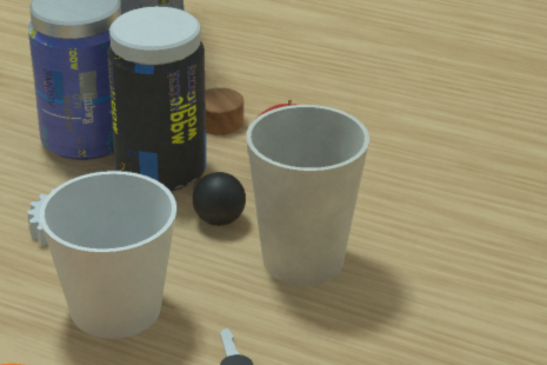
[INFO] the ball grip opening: 3.8 cm
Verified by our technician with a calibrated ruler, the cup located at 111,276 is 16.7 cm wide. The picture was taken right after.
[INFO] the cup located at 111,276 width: 16.7 cm
